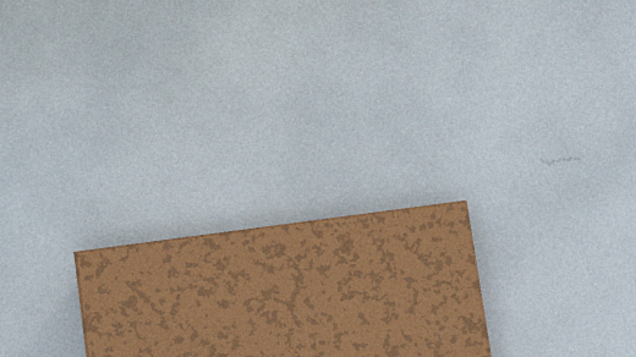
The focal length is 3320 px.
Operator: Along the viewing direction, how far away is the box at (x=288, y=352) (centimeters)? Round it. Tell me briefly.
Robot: Looks like 81cm.
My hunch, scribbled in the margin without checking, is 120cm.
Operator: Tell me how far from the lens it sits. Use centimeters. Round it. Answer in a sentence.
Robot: It's roughly 81cm from the lens.
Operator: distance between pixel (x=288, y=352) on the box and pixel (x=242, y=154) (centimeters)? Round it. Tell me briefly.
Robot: ~6cm
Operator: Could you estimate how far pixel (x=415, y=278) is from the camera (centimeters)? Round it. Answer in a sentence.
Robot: Its depth is about 81cm.
